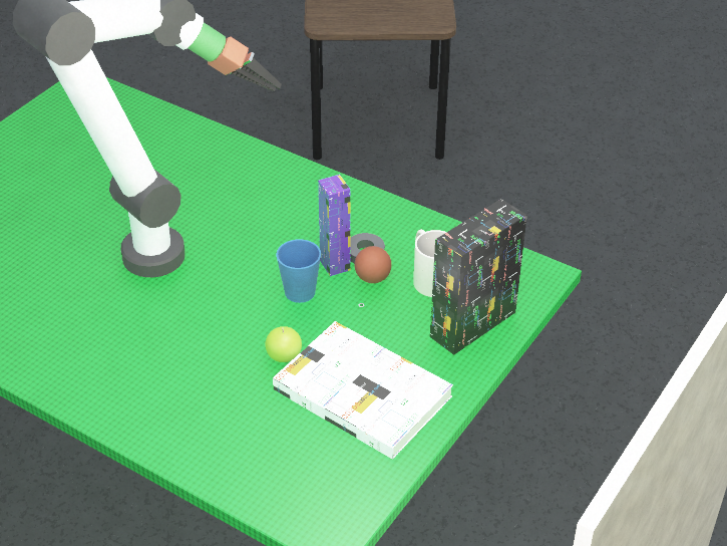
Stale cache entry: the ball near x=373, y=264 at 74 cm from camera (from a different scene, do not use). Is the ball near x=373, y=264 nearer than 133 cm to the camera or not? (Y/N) N
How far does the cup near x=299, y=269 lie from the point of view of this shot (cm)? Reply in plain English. About 223 cm.
